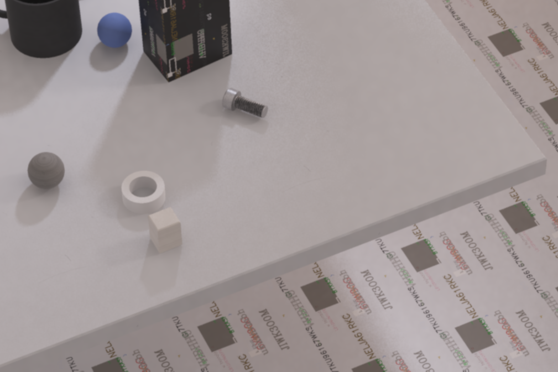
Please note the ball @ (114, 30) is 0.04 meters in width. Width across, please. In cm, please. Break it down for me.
Physical span ≈ 4.0 cm (your figure)
So the width is 4.0 cm.
